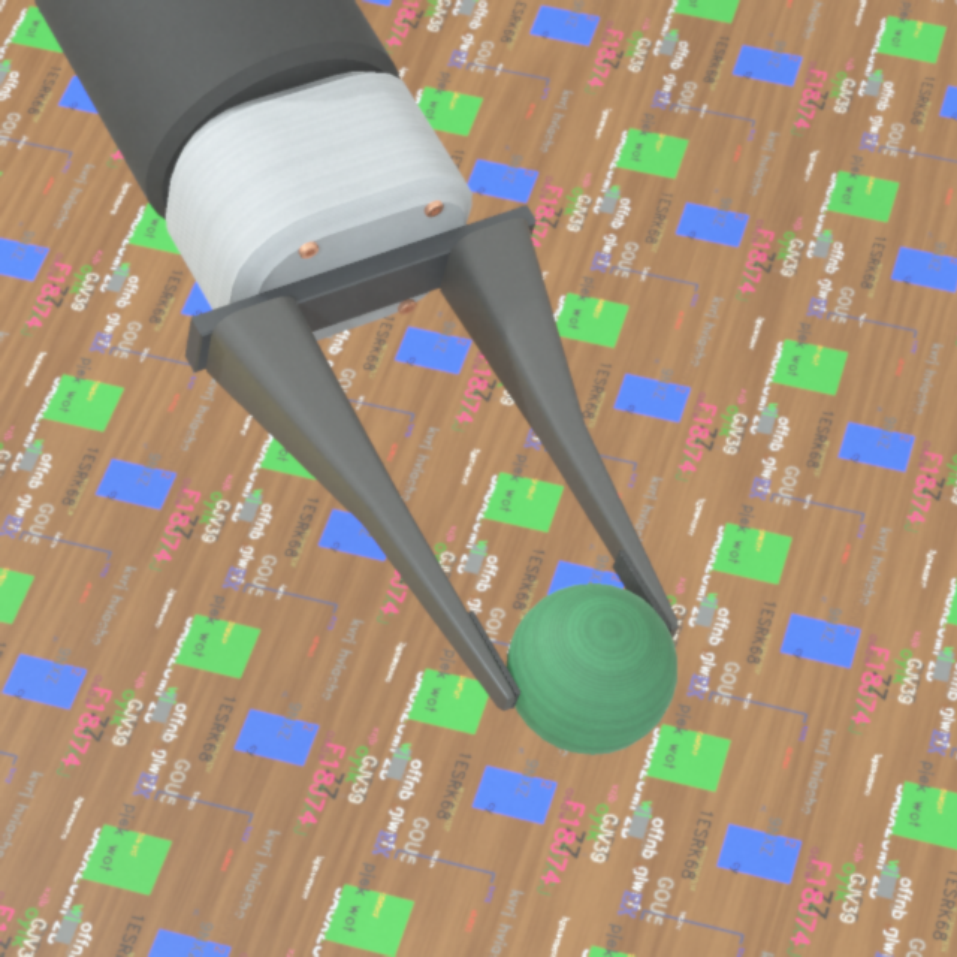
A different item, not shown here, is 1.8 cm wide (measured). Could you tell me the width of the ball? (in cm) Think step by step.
Distance from the camera ≈ 64.2 cm
Endpoints: (509, 669), (676, 669)
Size in the image = 676 − 509 = 167 px
Focal length ≈ 2810 px
Physical size = distance from the camera × size in the image ÷ focal length = 64.2 × 167 ÷ 2810 = 3.8 cm
